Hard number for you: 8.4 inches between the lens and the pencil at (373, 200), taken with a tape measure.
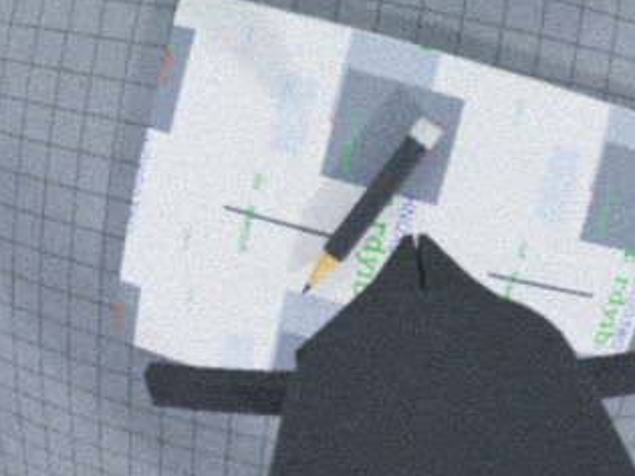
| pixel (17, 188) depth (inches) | 9.8 |
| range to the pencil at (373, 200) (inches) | 8.4 |
